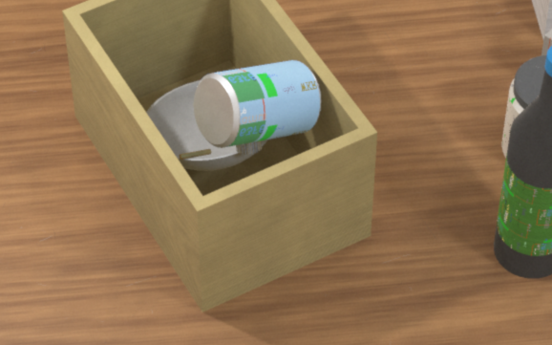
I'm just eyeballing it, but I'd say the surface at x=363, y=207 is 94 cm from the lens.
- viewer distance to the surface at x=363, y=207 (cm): 204
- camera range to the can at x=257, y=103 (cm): 193
